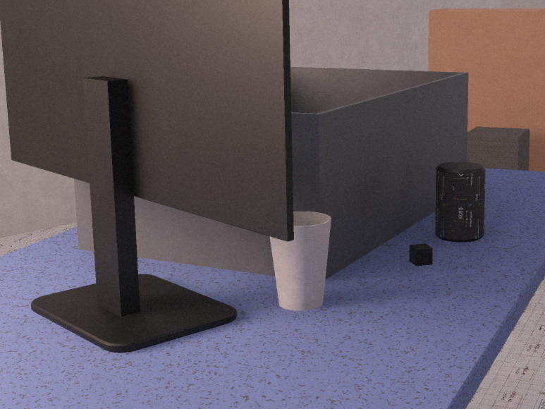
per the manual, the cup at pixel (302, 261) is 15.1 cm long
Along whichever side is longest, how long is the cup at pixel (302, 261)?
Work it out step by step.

True size ≈ 15.1 cm, as given
There's nothing to calculate: the length is 15.1 cm.
